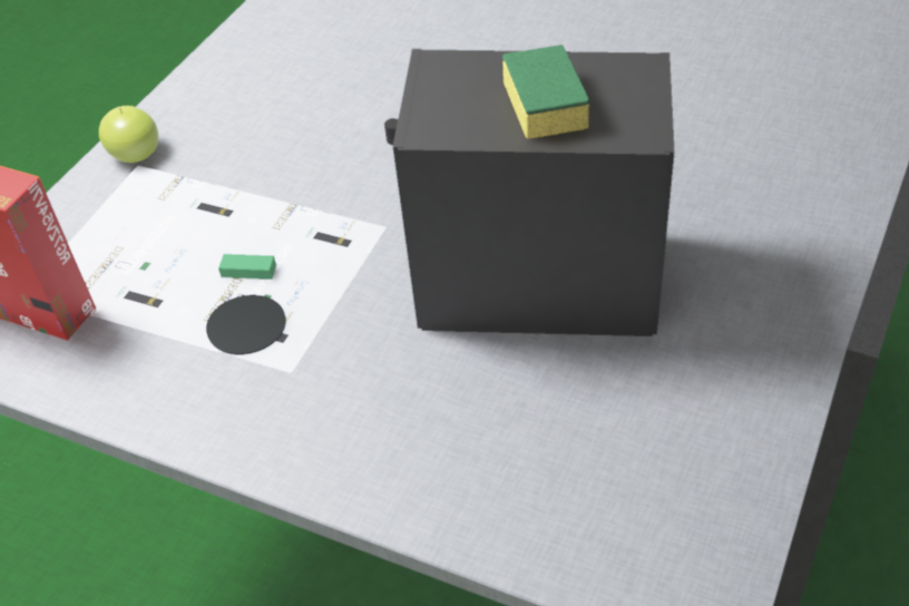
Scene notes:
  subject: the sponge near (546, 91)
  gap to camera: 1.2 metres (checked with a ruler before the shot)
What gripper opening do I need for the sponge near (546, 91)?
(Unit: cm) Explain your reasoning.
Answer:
Distance from the camera = 120.0 cm (as stated)
Edge pixels: (510, 97), (581, 85)
Apparent size = sqrt((581 - 510)^2 + (97 - 85)^2) = 72 px
Focal length: about 1160 px
Physical size = distance from the camera * apparent size / focal length = 120.0 * 72 / 1160 = 7.4 cm
